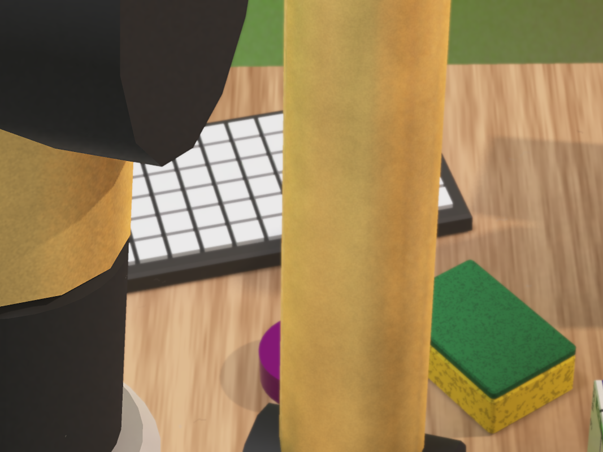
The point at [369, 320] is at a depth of 85.3 centimeters.
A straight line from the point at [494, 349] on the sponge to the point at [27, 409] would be 70 centimeters long.
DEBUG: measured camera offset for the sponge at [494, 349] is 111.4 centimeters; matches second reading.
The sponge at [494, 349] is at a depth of 111.4 centimeters.
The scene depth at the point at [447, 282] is 115.5 centimeters.
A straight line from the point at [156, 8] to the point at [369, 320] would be 48.2 centimeters long.
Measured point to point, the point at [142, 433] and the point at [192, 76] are 10.2 centimeters apart.
